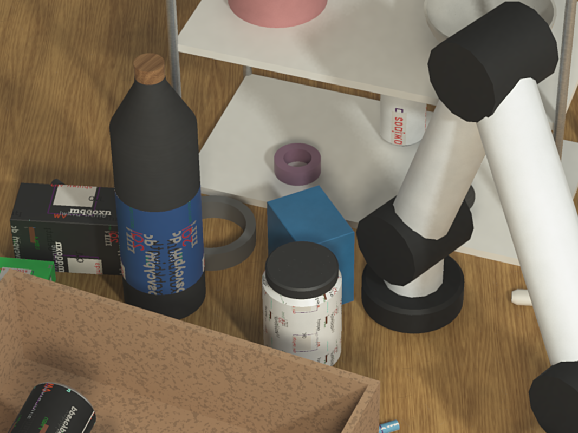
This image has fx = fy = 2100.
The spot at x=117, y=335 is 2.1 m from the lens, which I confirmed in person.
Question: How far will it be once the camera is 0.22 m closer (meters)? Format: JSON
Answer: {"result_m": 1.88}

